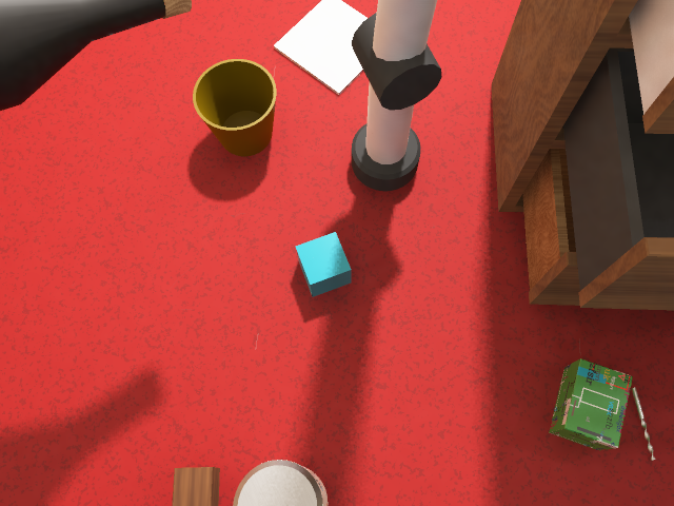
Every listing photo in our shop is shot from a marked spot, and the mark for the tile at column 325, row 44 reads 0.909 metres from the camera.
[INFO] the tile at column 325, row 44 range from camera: 0.909 metres
